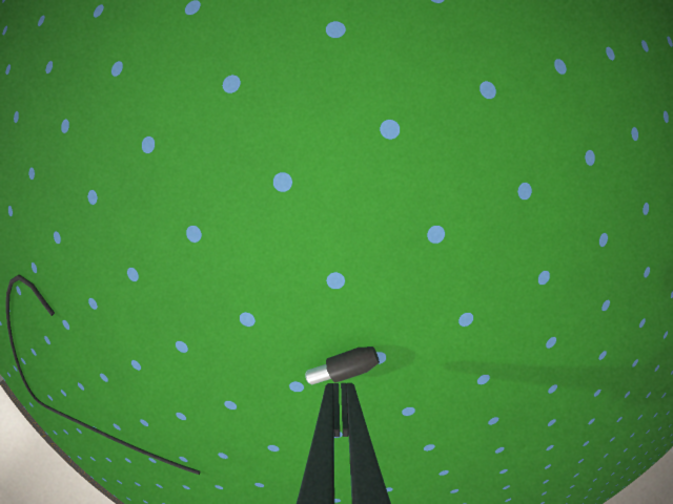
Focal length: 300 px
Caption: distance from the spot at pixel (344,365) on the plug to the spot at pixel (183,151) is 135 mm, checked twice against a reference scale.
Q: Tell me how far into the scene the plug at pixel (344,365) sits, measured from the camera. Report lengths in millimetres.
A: The depth is 147 mm.
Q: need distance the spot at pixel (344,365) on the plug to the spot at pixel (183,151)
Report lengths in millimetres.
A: I get 135 mm.
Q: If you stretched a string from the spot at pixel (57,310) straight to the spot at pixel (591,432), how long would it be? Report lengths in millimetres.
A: I get 528 mm.
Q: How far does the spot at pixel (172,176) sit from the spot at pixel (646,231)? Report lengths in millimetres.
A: I get 305 mm.
